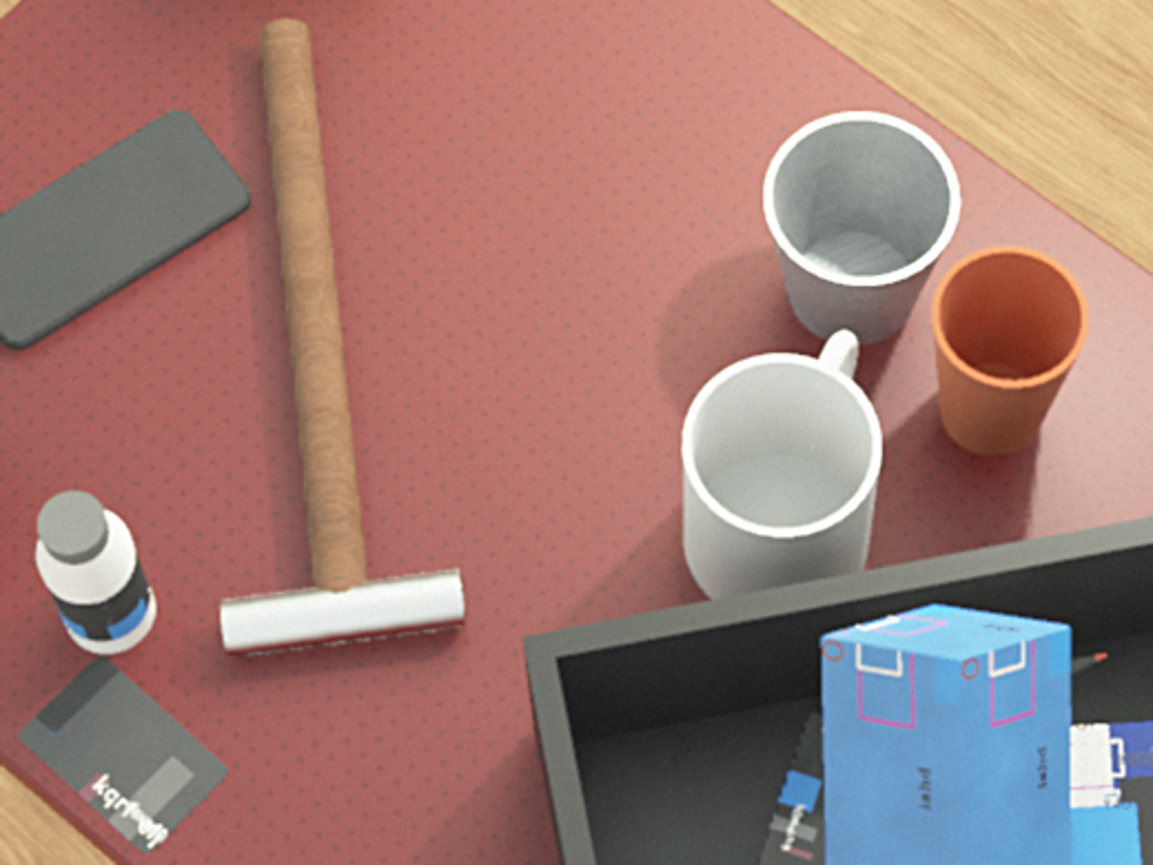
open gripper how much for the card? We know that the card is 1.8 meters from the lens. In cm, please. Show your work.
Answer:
Distance from the camera = 180.0 cm (your figure)
Edges: (82, 797), (162, 711)
Size in pixels = sqrt((162 - 82)^2 + (797 - 711)^2) = 117 px
Focal length: about 3310 px
True size = distance from the camera * size in pixels / focal length = 180.0 * 117 / 3310 = 6.4 cm
